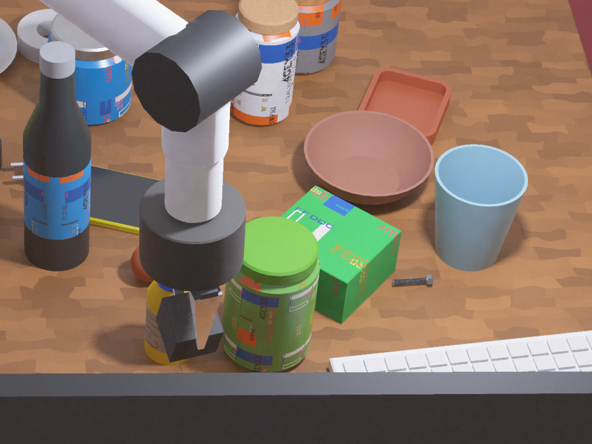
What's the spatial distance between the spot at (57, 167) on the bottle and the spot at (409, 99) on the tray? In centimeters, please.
46 centimeters.
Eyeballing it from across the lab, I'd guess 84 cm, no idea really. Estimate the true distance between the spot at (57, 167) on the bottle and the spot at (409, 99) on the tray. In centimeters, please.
46 centimeters.
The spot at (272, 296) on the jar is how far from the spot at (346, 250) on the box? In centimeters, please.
14 centimeters.
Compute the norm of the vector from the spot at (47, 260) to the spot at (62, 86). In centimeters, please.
19 centimeters.
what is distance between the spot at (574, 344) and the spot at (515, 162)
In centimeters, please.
18 centimeters.
